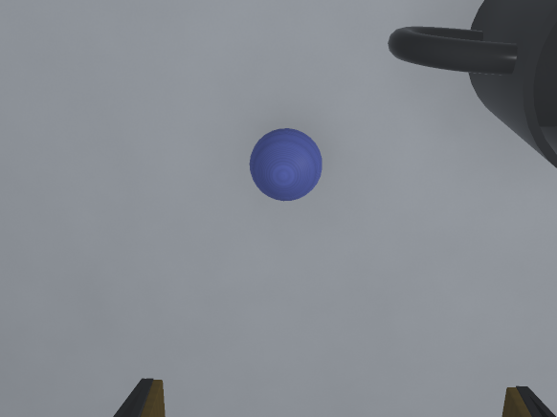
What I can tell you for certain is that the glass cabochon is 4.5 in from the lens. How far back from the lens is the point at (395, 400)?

Measured from the camera, the point at (395, 400) is 12.5 in away.

